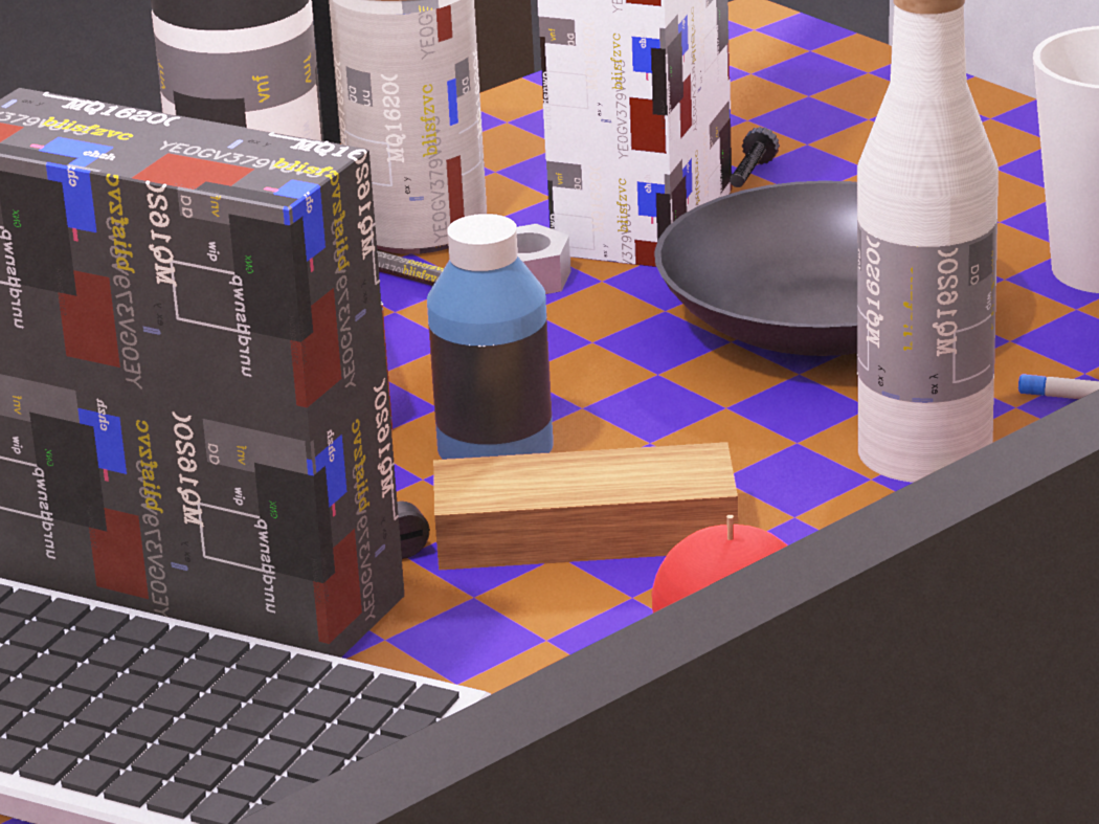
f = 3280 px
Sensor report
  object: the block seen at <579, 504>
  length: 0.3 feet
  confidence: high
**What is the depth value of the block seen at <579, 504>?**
3.2 feet

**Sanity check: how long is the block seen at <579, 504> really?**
0.3 feet

